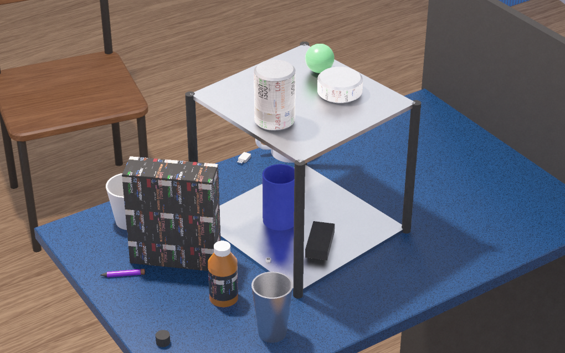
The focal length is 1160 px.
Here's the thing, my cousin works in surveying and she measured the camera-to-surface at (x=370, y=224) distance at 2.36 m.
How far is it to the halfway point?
1.18 m.

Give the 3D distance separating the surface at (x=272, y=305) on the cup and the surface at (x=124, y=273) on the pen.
About 0.35 m.

